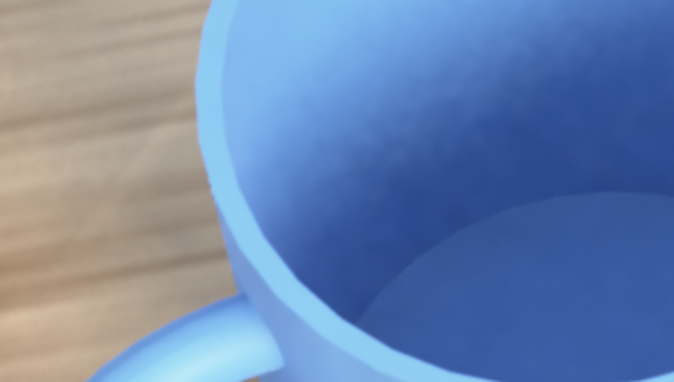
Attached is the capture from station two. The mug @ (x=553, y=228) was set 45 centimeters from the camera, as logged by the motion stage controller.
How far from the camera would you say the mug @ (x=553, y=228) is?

45 centimeters

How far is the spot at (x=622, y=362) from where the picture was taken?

About 44.2 centimeters

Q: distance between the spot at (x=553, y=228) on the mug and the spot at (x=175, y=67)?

About 4.8 centimeters

